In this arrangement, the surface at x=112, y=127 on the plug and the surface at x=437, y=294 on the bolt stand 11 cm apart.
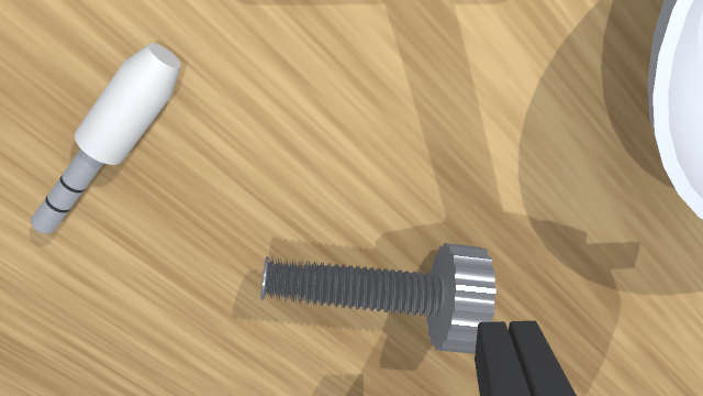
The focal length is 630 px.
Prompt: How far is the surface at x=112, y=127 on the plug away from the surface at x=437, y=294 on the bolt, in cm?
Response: It comes to 11cm.

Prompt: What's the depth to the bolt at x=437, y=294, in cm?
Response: 20cm from the camera.

